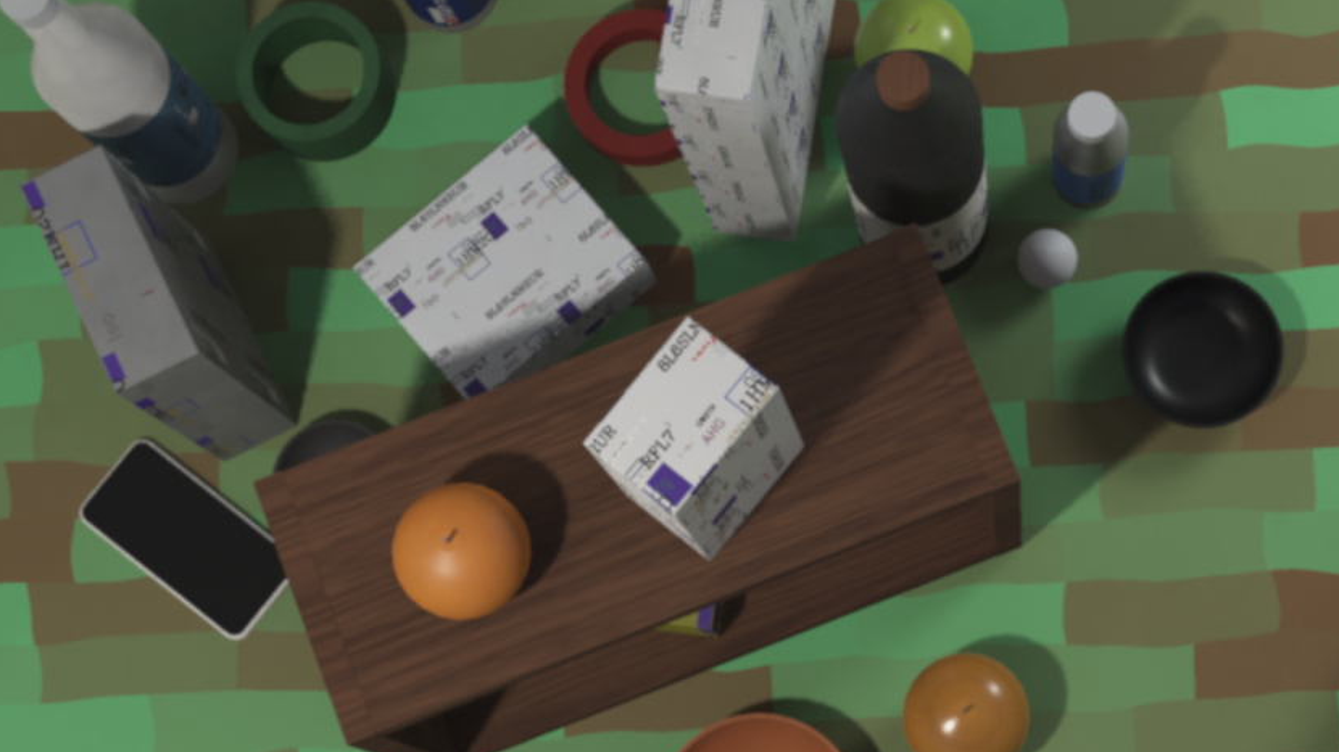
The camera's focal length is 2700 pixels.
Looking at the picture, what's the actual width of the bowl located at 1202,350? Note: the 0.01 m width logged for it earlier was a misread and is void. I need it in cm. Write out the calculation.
Depth: about 180.3 cm
Edge pixels: (1122, 349), (1283, 349)
Size in pixels = 1283 - 1122 = 161 px
Real size = depth * size in pixels / focal length = 180.3 * 161 / 2700 = 10.8 cm
